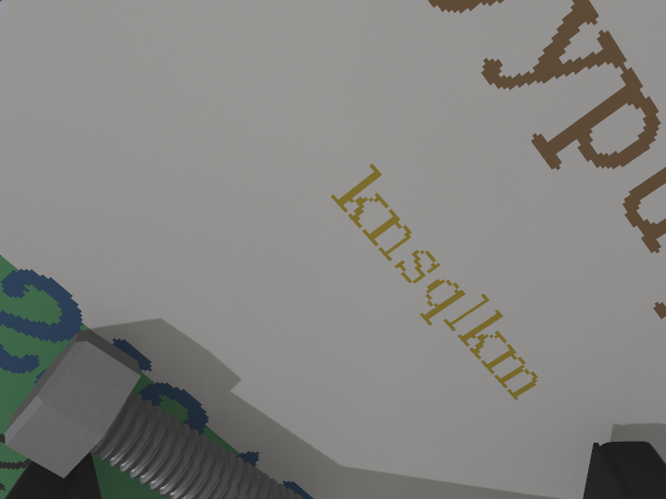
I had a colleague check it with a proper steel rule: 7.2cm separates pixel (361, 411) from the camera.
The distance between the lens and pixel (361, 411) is 7.2cm.
